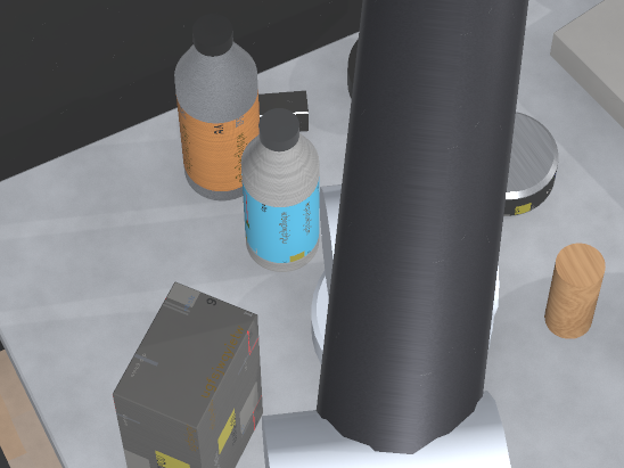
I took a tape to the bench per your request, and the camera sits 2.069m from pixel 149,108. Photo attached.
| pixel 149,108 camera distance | 2.069m. |
